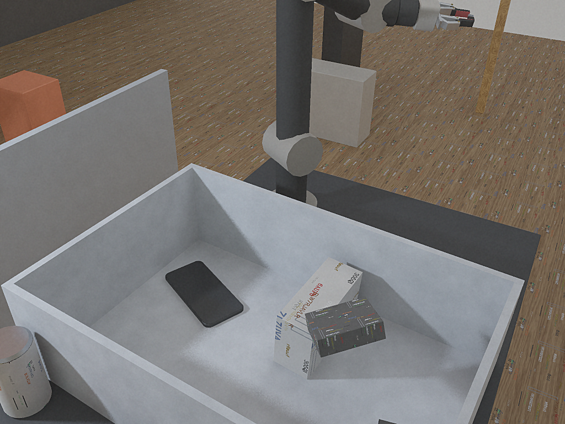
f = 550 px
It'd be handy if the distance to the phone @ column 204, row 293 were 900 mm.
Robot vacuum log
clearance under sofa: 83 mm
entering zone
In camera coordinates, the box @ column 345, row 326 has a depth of 718 mm.
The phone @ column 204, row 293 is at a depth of 968 mm.
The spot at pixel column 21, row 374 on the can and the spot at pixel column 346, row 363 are 462 mm apart.
